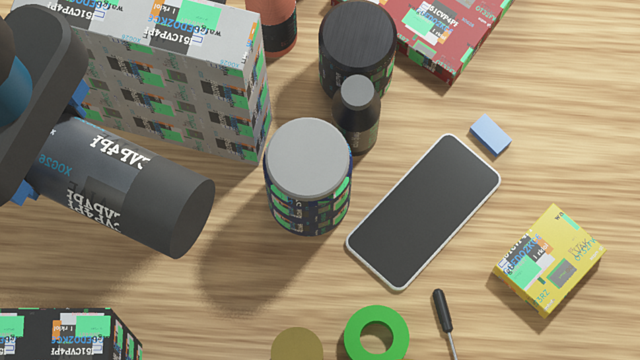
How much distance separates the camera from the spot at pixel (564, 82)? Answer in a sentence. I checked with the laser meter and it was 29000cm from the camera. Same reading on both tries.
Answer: That 29000cm doesn't fit this picture. I'd estimate 137.4cm.
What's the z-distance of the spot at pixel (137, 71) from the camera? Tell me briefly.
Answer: Roughly 115.8cm from the viewpoint.
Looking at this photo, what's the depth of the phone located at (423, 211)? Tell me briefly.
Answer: 133.1cm from the camera.
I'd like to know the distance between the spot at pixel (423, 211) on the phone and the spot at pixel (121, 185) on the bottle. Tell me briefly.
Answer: Roughly 47.9cm in a straight line.
